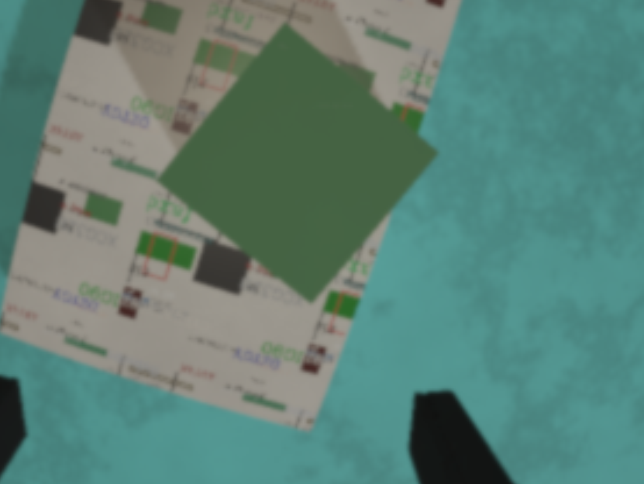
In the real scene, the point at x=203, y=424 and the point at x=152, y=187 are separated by 4.3 in, point to point.
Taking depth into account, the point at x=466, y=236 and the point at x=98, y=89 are 5.9 in apart.
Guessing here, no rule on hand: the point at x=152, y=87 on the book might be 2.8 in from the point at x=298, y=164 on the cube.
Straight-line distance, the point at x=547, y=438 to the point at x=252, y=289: 6.2 in.
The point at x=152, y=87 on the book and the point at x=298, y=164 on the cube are 2.9 in apart.
